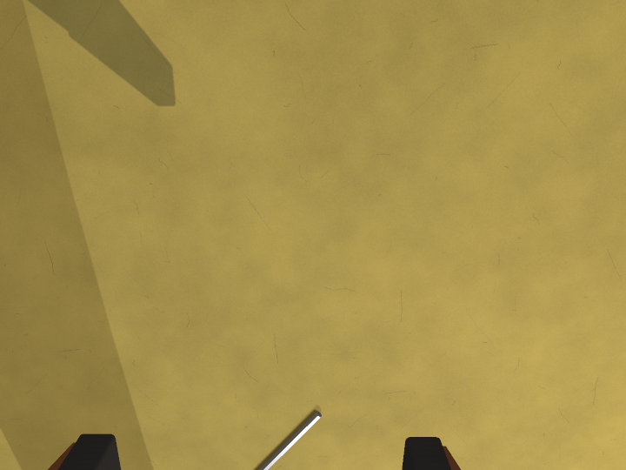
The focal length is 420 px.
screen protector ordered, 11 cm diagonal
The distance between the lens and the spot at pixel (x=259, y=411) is 27.7 cm.
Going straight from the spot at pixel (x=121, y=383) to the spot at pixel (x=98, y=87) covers 17.9 cm.
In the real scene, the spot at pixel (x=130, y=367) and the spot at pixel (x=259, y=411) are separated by 8.7 cm, point to point.
